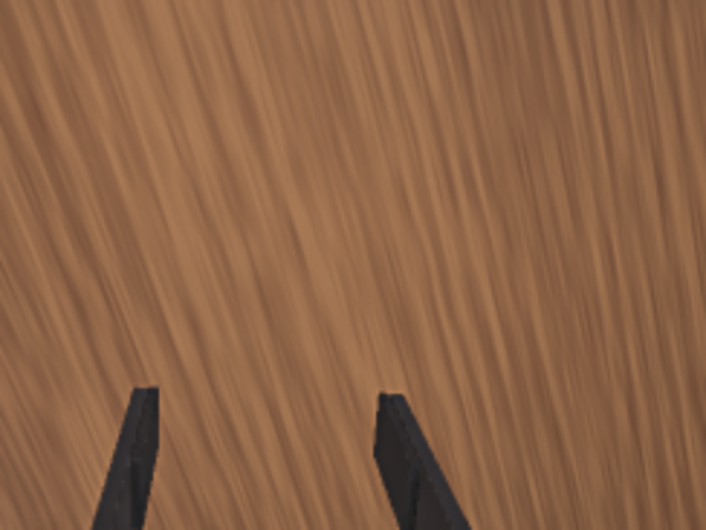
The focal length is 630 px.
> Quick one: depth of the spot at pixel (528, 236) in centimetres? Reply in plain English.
It's 20 cm away.
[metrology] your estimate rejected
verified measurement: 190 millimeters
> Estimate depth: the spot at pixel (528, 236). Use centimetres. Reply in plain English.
19 cm, as you mentioned.
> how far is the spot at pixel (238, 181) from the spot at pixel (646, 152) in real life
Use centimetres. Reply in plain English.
It comes to 11.4 cm.
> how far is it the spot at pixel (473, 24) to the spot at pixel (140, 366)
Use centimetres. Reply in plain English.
Straight line: 13 cm.
